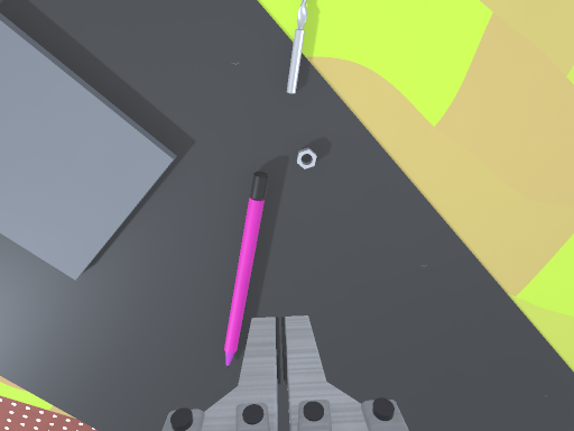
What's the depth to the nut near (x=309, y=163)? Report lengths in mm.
191 mm from the camera.
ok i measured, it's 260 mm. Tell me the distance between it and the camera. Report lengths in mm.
260 mm, going by the figure you gave.
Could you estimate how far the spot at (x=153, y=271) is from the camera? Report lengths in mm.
Depth: 302 mm.
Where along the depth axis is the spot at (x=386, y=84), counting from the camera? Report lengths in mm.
It's 244 mm away.
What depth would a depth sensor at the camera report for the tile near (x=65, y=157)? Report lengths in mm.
Depth: 252 mm.
